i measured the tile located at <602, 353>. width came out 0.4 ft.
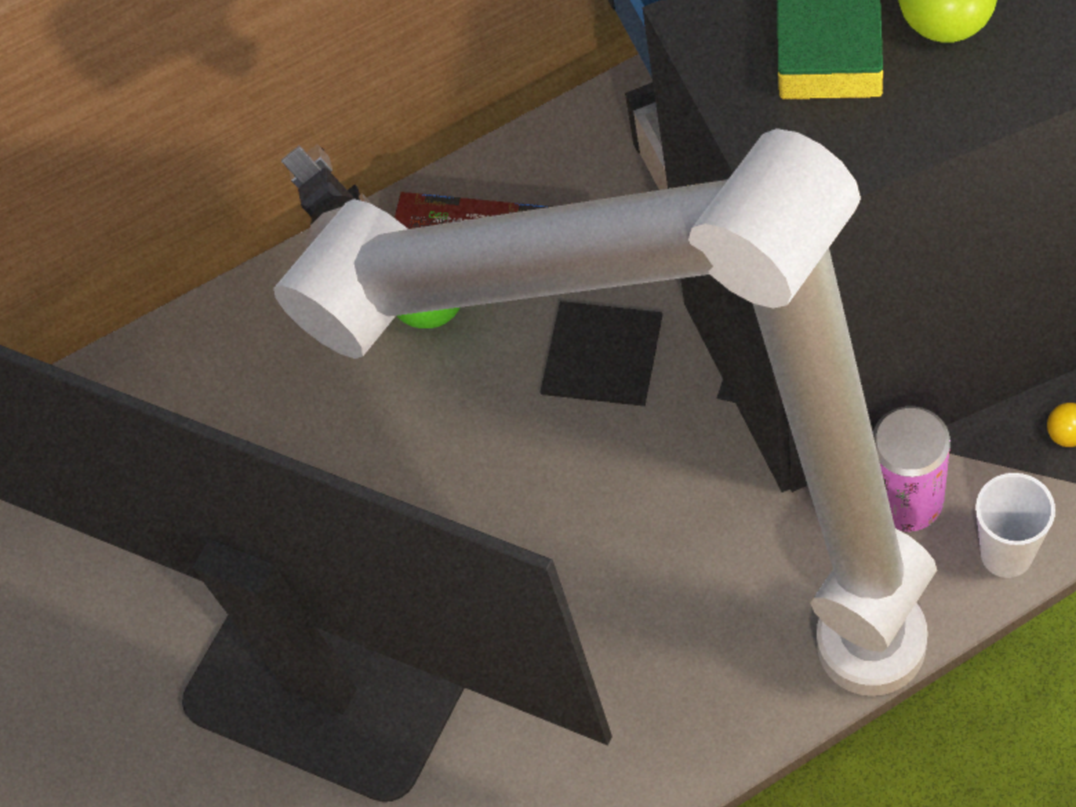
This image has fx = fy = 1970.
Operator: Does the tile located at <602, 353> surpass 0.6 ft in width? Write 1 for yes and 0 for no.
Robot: 0
